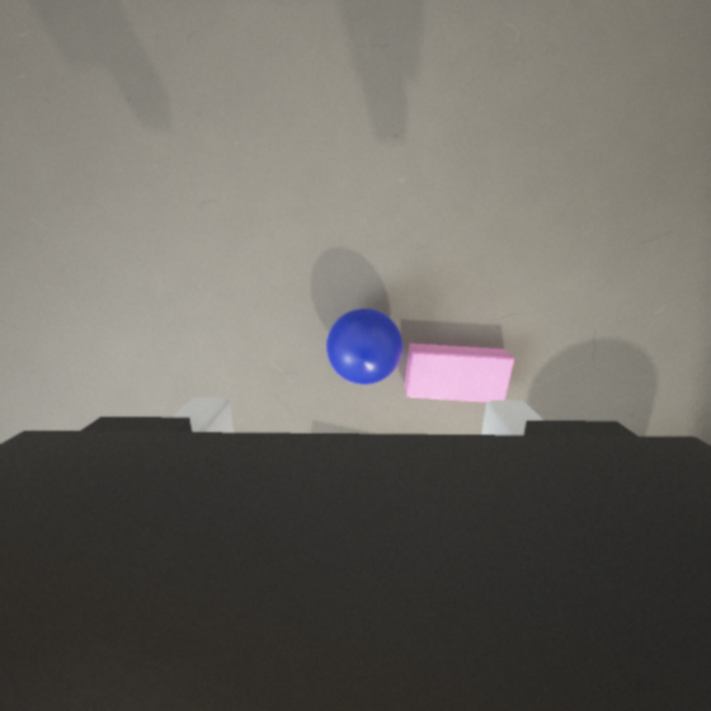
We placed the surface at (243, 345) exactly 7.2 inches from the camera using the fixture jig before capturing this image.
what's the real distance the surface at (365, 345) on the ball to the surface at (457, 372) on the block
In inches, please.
roughly 2.1 inches
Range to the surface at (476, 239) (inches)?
roughly 6.2 inches
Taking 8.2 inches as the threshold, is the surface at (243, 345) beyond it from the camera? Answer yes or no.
no
